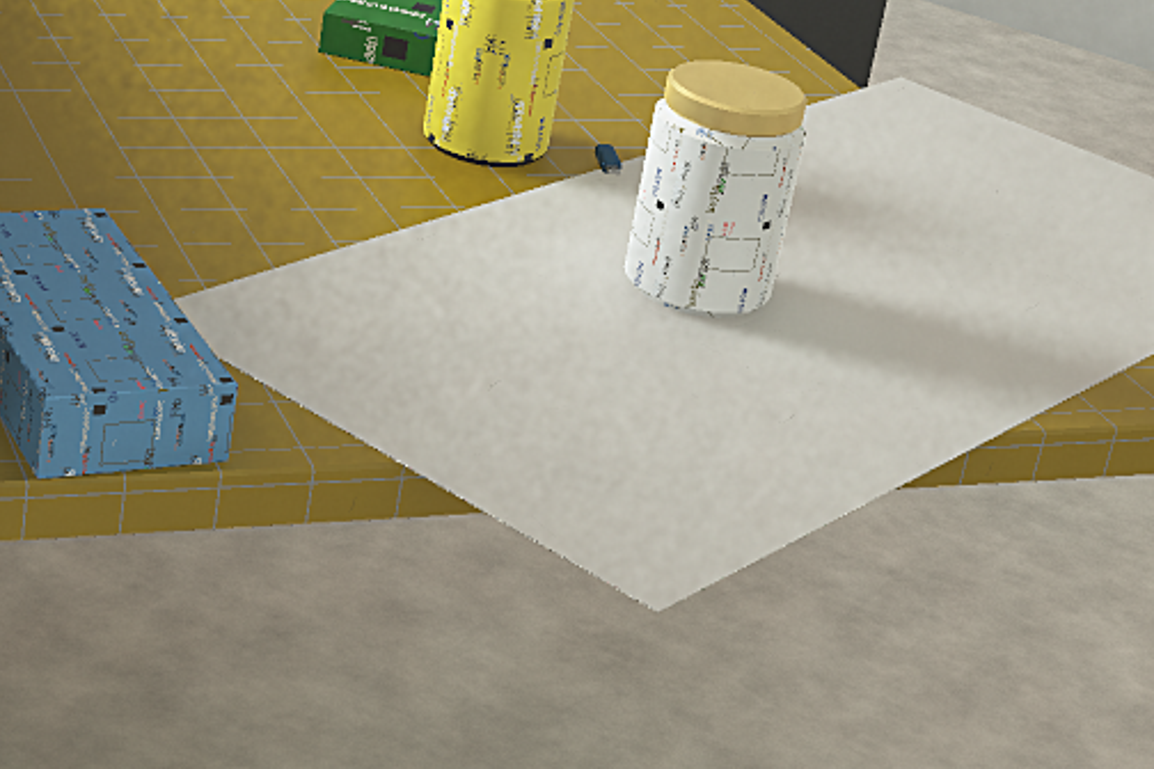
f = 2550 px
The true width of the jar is 7.5cm.
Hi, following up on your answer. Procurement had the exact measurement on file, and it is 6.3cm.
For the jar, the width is 6.3cm.
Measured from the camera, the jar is 108.7cm away.
